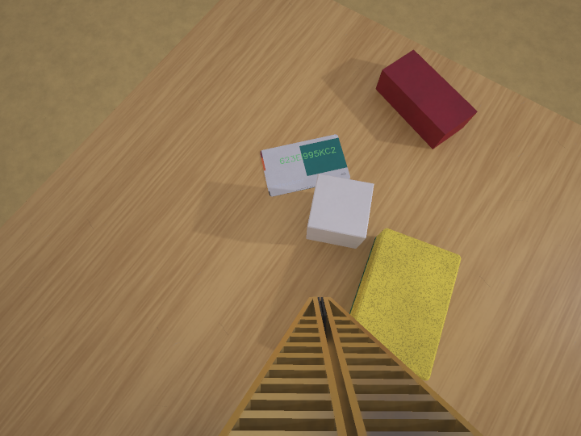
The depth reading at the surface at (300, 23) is 38 centimeters.
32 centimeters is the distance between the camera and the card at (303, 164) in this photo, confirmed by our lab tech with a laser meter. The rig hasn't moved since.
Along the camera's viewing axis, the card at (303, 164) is 32 centimeters out.
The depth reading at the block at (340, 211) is 26 centimeters.
